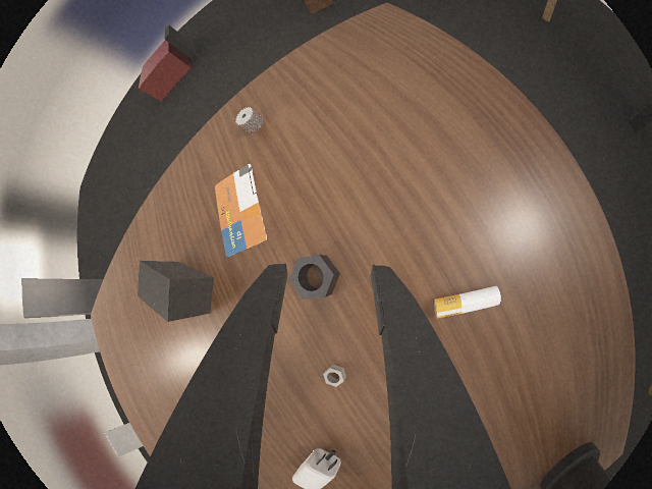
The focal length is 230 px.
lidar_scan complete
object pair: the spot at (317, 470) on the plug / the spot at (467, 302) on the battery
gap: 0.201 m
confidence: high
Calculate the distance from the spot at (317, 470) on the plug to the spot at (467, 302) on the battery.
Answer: 0.201 m
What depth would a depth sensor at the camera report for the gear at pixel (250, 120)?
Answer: about 0.206 m
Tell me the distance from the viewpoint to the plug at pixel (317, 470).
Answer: about 0.141 m
